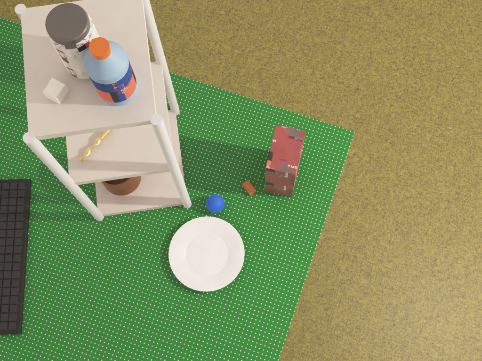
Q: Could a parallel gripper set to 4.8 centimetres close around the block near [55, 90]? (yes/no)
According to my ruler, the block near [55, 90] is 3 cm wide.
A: yes
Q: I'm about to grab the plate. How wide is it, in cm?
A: around 16.2 centimetres
